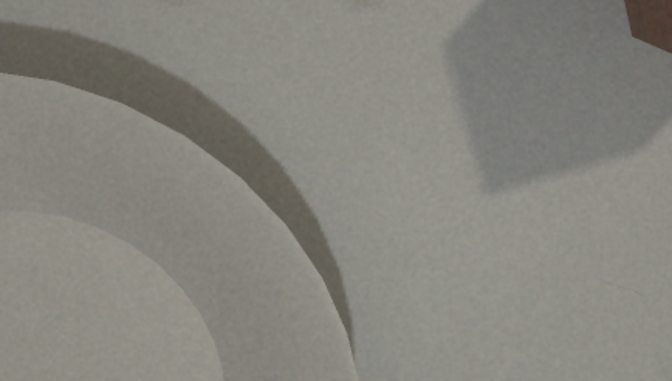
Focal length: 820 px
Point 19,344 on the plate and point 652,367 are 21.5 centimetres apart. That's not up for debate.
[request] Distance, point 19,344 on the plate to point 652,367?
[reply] 21.5 centimetres, as you mentioned.
